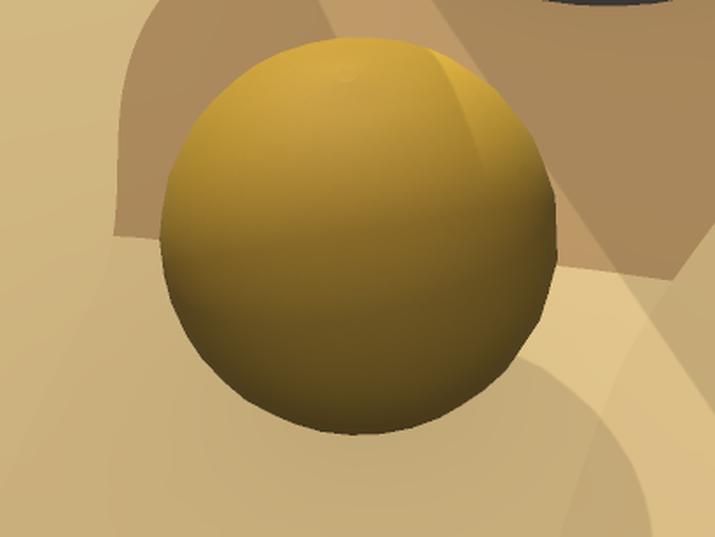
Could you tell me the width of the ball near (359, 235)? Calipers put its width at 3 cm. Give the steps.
Actual span = 3.0 cm (as stated)
No estimate is needed, so the answer is 3.0 cm.
